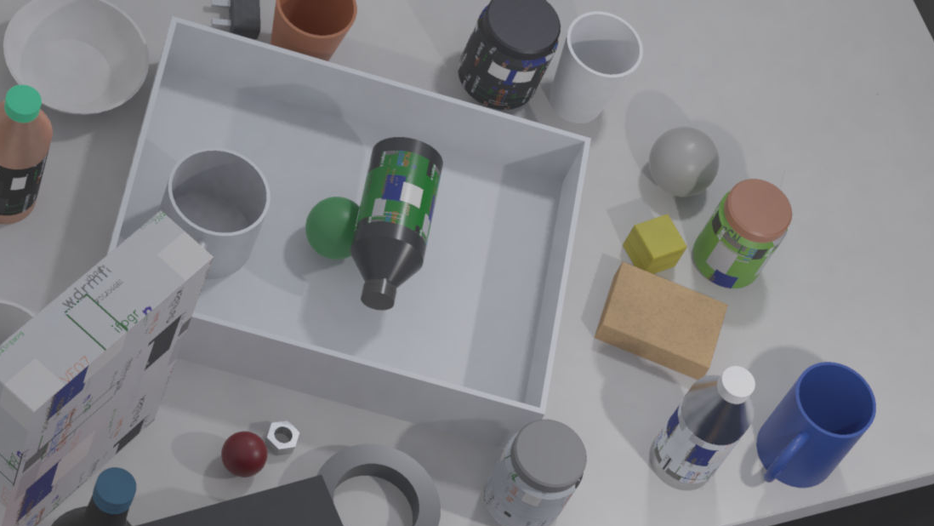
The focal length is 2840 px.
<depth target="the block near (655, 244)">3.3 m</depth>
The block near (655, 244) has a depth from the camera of 3.3 m.
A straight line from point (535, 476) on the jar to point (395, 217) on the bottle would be 0.3 m long.
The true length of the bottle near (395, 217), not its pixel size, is 0.2 m.
